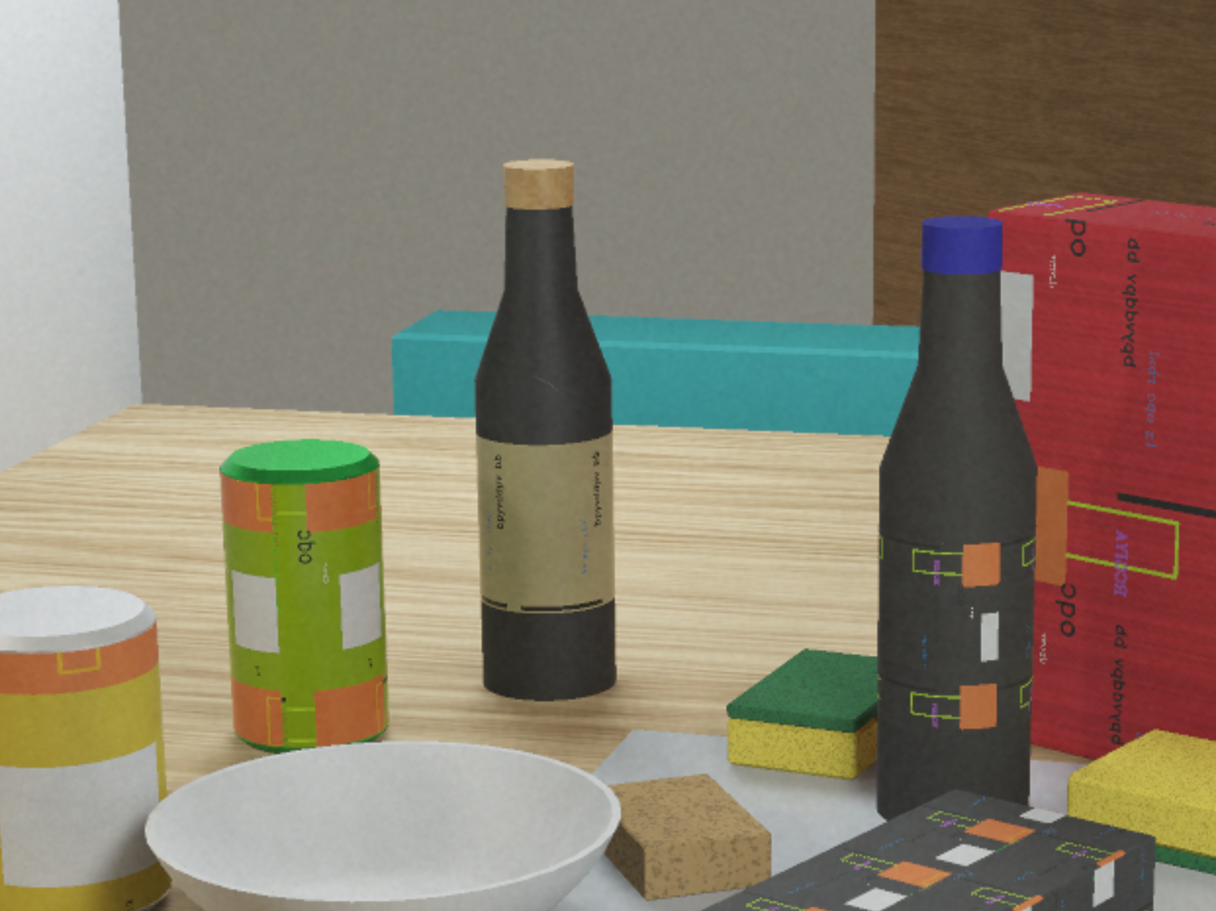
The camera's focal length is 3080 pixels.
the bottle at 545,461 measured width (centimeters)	5.8
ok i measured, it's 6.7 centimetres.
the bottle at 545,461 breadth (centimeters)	6.7
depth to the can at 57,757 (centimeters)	123.3
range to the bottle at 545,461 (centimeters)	151.9
